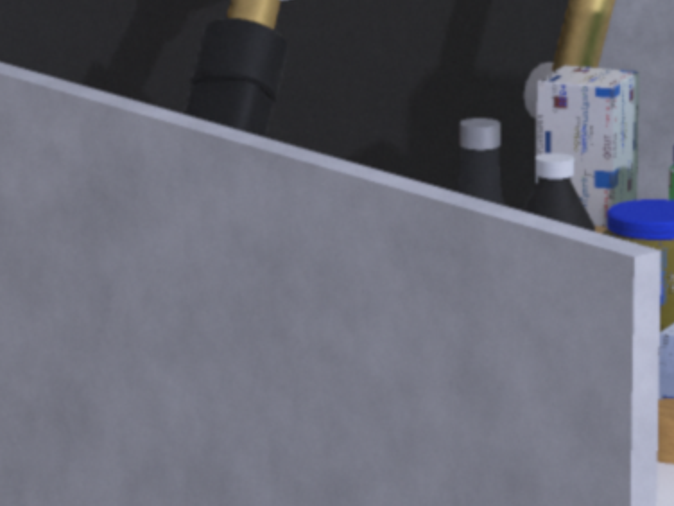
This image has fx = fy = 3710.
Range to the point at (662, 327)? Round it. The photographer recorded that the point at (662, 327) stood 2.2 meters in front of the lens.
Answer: 2.2 meters
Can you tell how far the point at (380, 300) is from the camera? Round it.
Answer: 1.7 meters
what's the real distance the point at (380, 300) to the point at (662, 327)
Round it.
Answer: 0.6 meters
